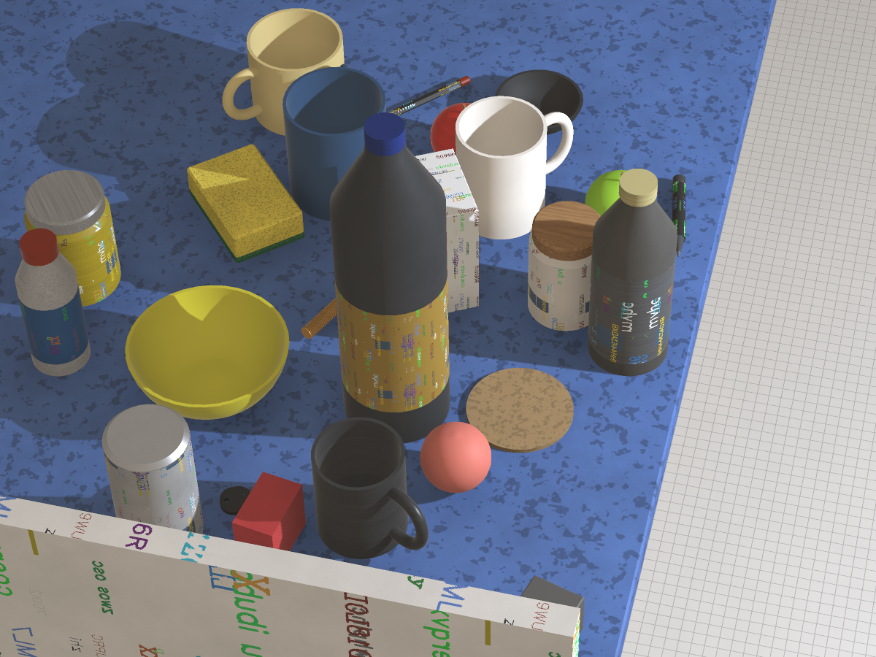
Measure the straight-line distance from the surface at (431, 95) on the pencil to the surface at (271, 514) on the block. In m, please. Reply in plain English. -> Approximately 0.54 m.
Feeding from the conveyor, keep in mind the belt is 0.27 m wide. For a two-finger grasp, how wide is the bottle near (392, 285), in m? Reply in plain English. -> 0.09 m wide.
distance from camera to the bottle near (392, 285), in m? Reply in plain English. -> Roughly 1.74 m.
